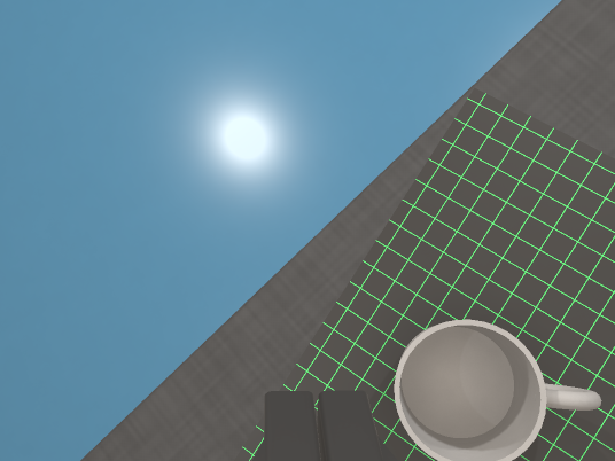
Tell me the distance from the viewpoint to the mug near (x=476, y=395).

about 0.397 meters

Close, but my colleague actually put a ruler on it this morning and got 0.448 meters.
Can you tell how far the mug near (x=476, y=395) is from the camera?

0.448 meters

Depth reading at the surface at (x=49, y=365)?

about 1.619 meters

